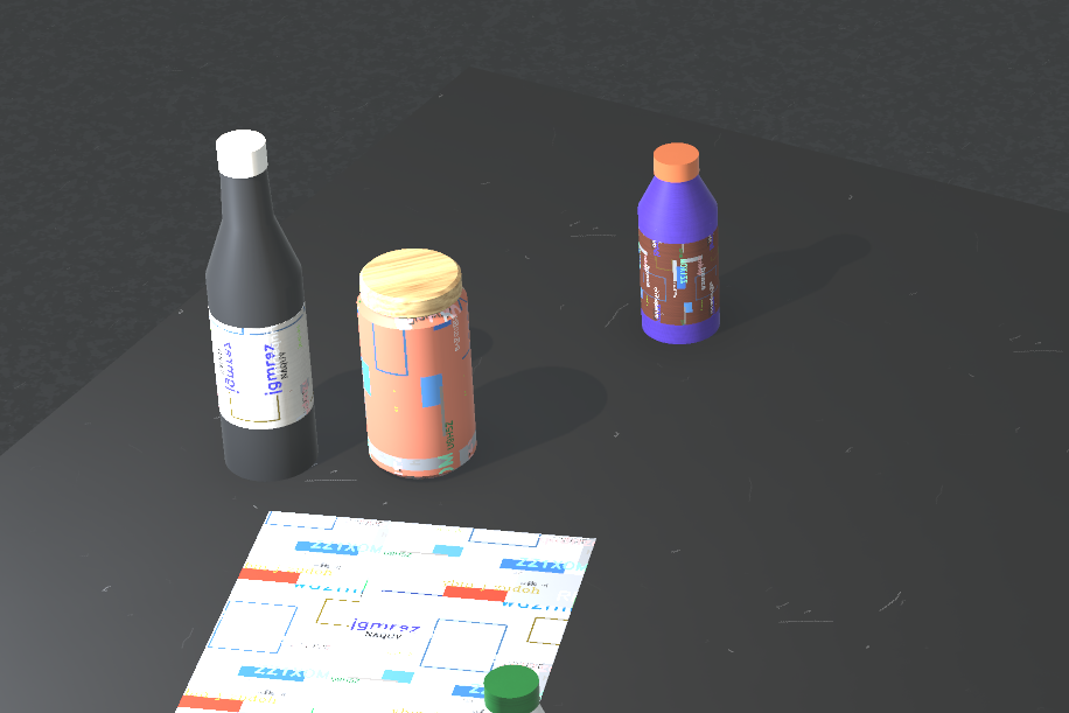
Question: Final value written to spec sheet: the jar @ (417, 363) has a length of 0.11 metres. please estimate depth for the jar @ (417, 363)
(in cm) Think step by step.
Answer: Actual size ≈ 11.0 cm (as stated)
Endpoints: (408, 248), (424, 478)
Apparent size = √((424 - 408)² + (478 - 248)²) = 231 px
Focal length ≈ 3980 px
Depth = focal length · actual size / apparent size = 3980 · 11.0 / 231 = 189.5 cm
